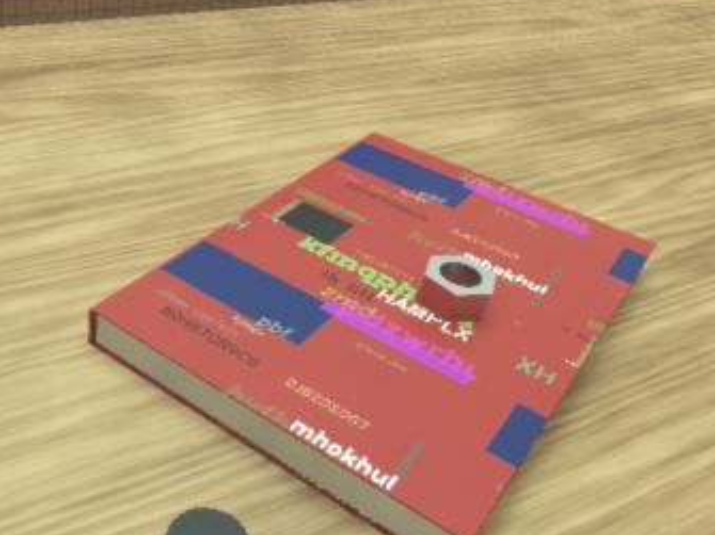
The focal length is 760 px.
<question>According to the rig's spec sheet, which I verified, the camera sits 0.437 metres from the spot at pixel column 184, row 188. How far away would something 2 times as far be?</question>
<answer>0.874 metres</answer>
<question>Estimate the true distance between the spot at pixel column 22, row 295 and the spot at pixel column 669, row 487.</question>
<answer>0.283 metres</answer>
